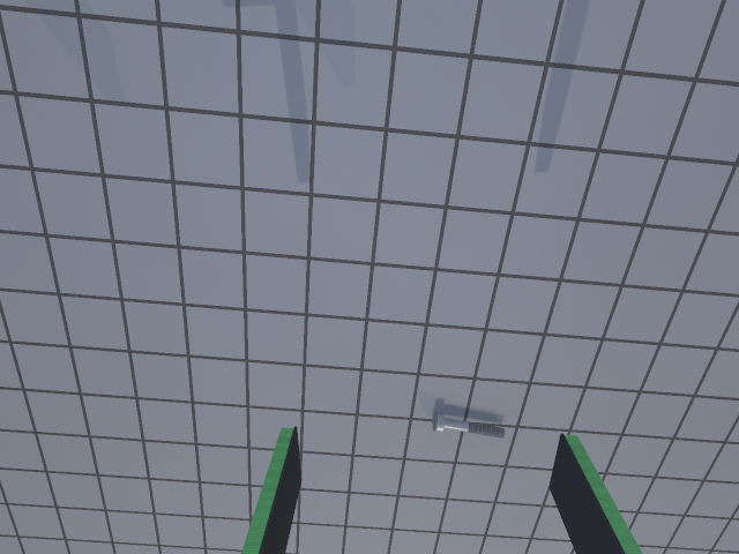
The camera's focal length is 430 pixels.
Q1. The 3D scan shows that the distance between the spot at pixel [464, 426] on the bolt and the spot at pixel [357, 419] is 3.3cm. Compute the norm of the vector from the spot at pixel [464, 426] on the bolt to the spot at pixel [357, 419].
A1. No need to estimate: it's 3.3cm.

